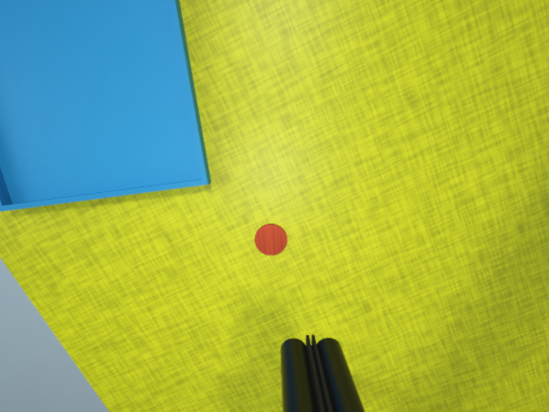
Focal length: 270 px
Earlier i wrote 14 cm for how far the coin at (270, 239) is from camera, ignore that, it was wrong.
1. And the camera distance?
21 cm
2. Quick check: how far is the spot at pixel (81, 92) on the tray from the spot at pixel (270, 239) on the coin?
17 cm
